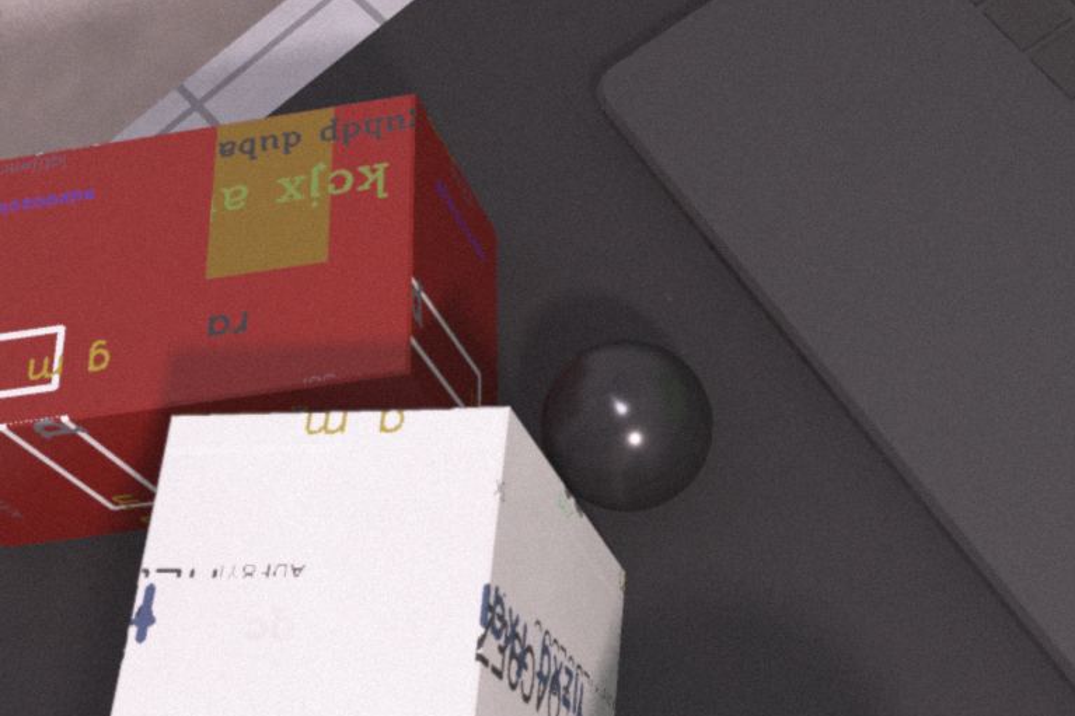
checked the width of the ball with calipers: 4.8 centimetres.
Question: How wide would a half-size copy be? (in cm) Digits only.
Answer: 2.4

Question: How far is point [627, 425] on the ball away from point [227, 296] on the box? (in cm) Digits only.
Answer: 11.4

